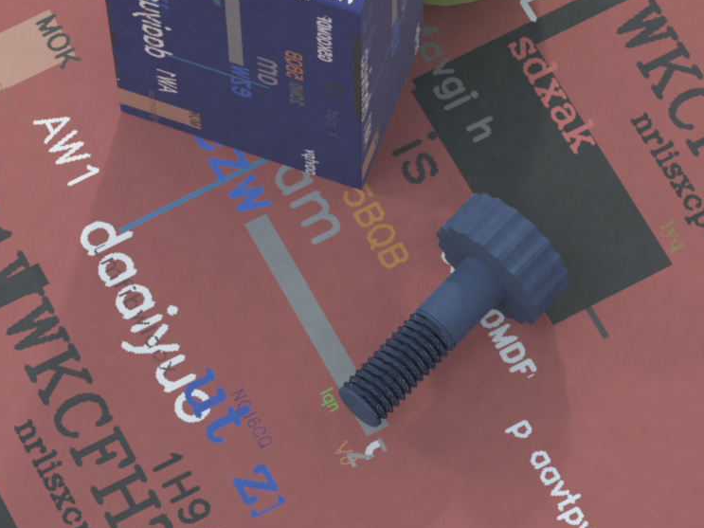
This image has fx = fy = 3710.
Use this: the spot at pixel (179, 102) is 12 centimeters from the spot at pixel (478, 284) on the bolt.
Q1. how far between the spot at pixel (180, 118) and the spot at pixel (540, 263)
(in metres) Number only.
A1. 0.14

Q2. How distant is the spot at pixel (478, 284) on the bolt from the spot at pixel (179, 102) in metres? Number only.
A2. 0.12

